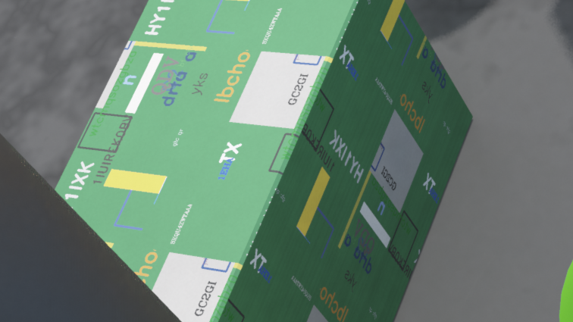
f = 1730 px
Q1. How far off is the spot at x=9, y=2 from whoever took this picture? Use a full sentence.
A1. The range from the camera to the spot at x=9, y=2 is 617mm.

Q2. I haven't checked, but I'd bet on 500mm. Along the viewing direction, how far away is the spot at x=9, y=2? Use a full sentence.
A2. The camera sees the spot at x=9, y=2 at a depth of 617mm.

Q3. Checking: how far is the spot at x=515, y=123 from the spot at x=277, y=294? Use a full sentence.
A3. The 3D distance between the spot at x=515, y=123 and the spot at x=277, y=294 comes to 107mm.

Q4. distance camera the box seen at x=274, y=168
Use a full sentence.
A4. The range from the camera to the box seen at x=274, y=168 is 419mm.

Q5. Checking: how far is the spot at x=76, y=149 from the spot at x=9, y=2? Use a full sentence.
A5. The 3D distance between the spot at x=76, y=149 and the spot at x=9, y=2 comes to 180mm.

